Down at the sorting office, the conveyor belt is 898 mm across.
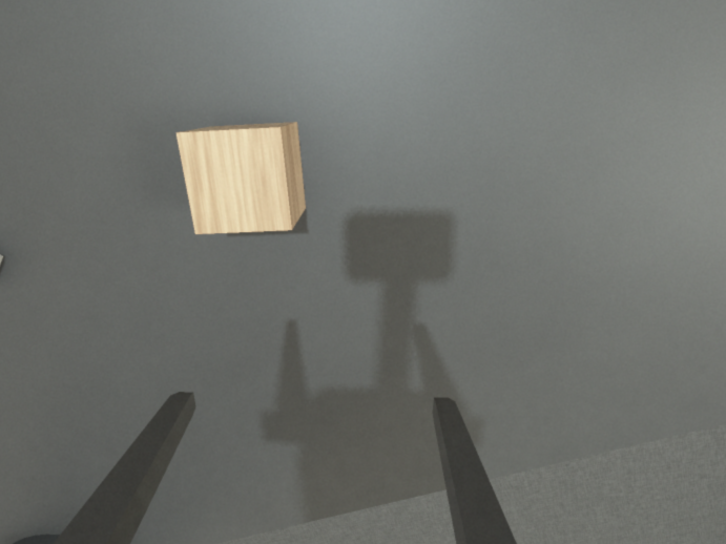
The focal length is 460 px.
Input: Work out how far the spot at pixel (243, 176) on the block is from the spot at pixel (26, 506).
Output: The vector from the spot at pixel (243, 176) on the block to the spot at pixel (26, 506) has a length of 264 mm.
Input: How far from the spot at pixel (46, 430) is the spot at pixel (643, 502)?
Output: Going straight from the spot at pixel (643, 502) to the spot at pixel (46, 430) covers 1590 mm.
